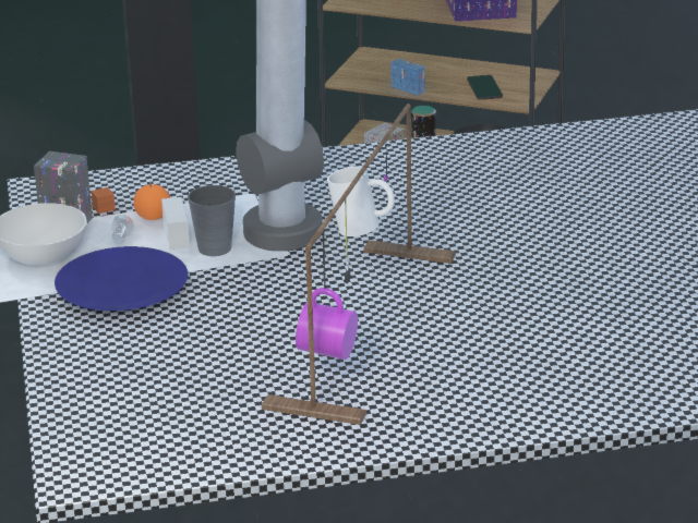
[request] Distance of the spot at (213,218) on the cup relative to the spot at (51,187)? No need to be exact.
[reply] 1 ft
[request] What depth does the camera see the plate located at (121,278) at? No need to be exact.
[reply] 11 ft
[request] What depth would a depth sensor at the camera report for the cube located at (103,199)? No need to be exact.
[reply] 12 ft
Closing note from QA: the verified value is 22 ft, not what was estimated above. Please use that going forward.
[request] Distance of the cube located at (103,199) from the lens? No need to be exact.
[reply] 22 ft
